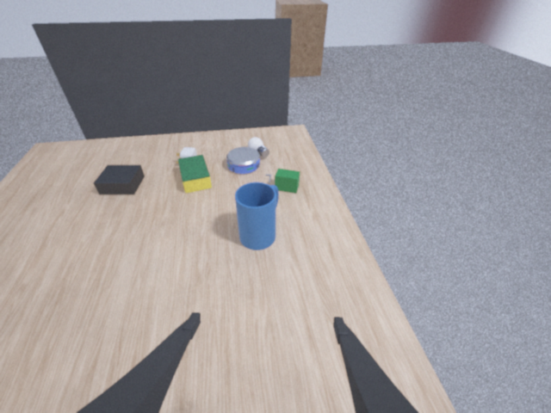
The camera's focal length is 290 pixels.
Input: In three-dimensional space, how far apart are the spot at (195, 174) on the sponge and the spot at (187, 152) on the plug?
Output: 9.4 centimeters
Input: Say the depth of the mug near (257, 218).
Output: 49.1 centimeters
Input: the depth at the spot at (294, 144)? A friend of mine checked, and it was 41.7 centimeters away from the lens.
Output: 41.7 centimeters
